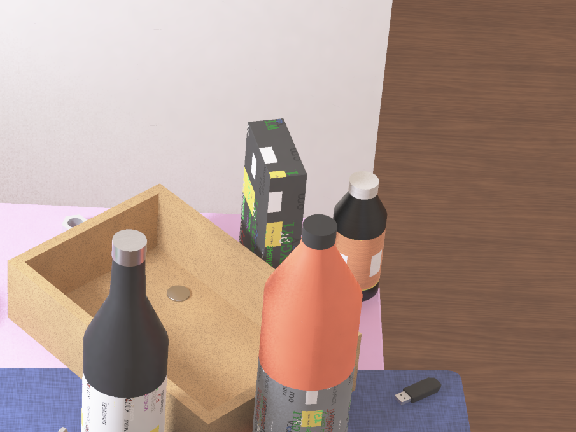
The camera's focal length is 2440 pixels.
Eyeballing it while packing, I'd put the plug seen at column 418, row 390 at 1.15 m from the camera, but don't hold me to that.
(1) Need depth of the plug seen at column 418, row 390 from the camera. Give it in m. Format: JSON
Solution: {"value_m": 2.41}
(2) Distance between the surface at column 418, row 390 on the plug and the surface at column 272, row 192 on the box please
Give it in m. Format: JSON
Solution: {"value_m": 0.24}
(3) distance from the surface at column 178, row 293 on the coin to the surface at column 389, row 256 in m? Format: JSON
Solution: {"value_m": 1.28}
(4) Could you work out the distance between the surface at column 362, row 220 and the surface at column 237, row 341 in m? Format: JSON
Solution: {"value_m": 0.18}
